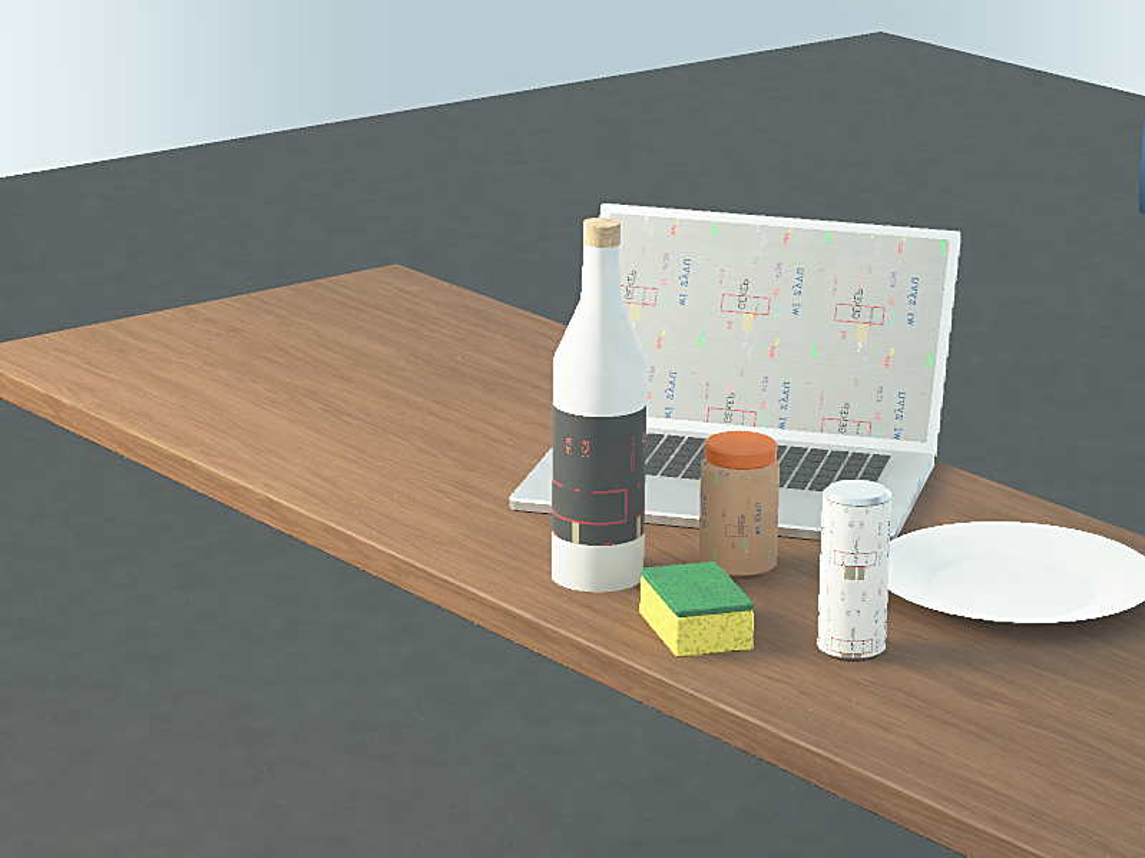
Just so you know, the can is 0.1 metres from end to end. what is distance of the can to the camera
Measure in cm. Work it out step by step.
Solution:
True span = 10.0 cm, as given
Edges: (851, 661), (857, 480)
Apparent span = √((857 − 851)² + (661 − 480)²) = 181 px
Focal length ≈ 3500 px
Distance = focal length × true span / apparent span = 3500 × 10.0 / 181 = 193.4 cm
